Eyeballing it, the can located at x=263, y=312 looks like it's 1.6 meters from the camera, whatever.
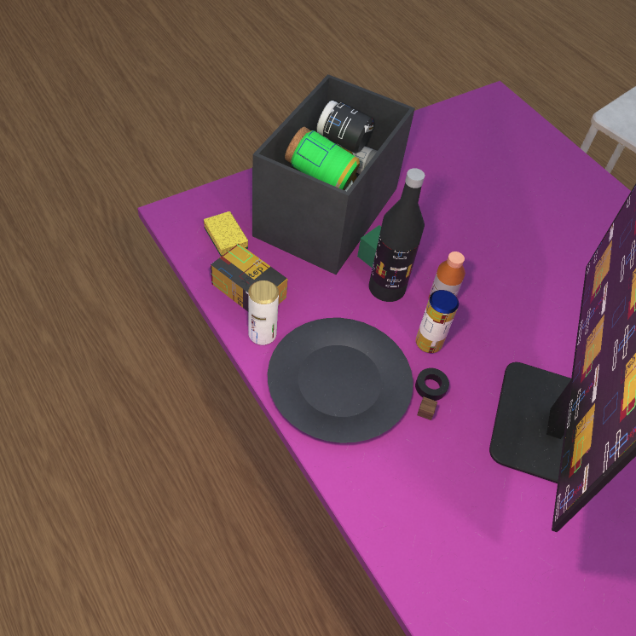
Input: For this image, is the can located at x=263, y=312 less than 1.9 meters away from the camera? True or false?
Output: true
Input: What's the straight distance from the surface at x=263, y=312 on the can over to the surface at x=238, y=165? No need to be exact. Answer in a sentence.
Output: The 3D distance between the surface at x=263, y=312 on the can and the surface at x=238, y=165 comes to 1.7 meters.
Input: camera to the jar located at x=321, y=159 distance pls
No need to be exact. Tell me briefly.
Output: The jar located at x=321, y=159 sits 1.3 meters from the camera.
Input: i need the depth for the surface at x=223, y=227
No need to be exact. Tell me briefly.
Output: The surface at x=223, y=227 is at a depth of 1.4 meters.
